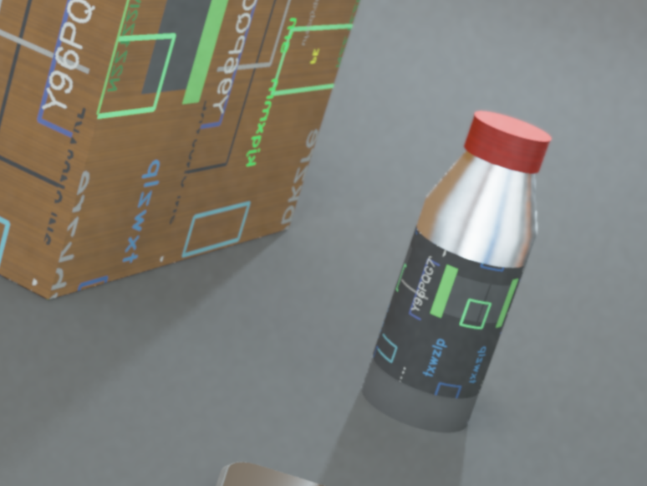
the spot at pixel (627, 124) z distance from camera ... 136 centimeters.
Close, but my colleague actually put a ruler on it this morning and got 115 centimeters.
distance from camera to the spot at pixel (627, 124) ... 115 centimeters.
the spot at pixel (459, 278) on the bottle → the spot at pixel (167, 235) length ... 13 centimeters.
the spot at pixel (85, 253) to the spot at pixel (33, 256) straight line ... 2 centimeters.
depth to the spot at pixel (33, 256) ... 52 centimeters.
